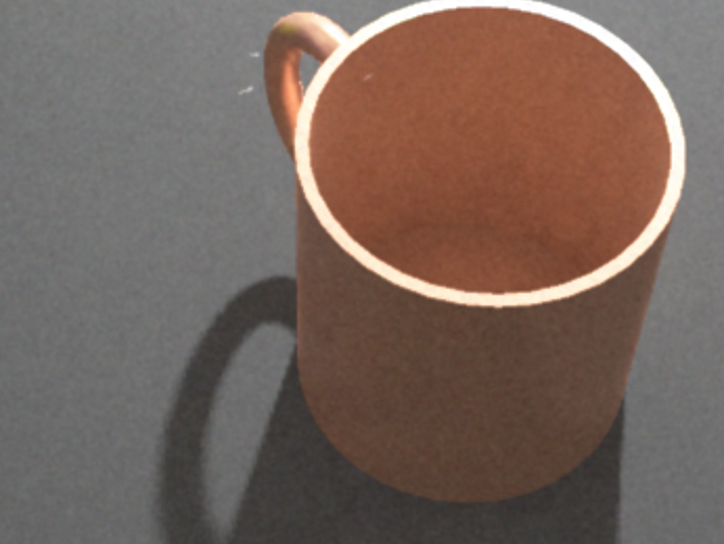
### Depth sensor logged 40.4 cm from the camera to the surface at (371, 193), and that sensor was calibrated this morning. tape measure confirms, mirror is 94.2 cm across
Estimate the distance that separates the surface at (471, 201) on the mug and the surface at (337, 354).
6.8 cm

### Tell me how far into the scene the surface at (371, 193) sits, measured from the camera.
40.4 cm

